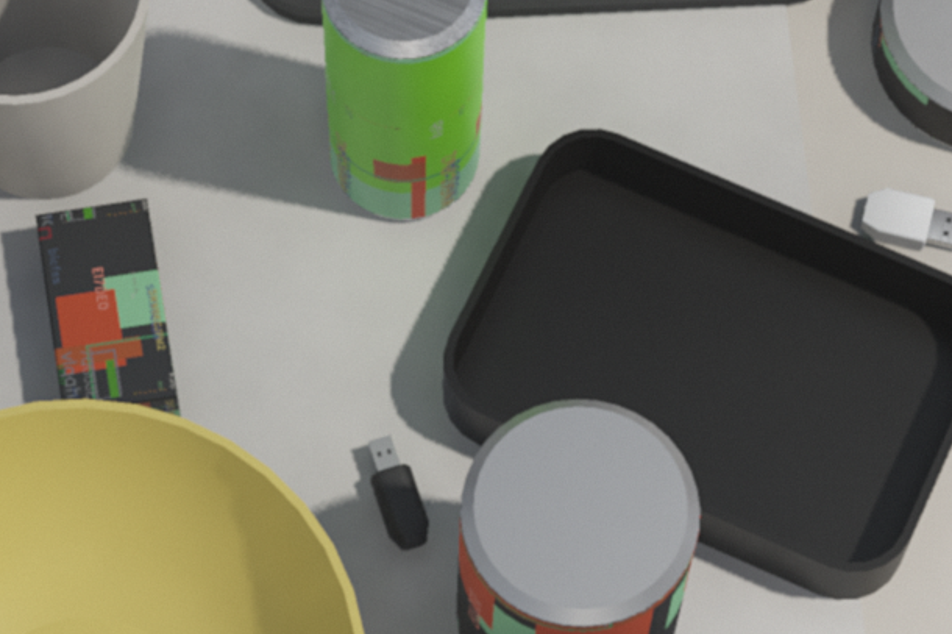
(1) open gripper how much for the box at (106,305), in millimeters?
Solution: 39
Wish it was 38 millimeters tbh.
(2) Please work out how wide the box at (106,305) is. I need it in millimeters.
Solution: 39
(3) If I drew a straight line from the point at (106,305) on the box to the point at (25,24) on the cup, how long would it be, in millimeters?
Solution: 113
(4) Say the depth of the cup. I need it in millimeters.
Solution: 1250
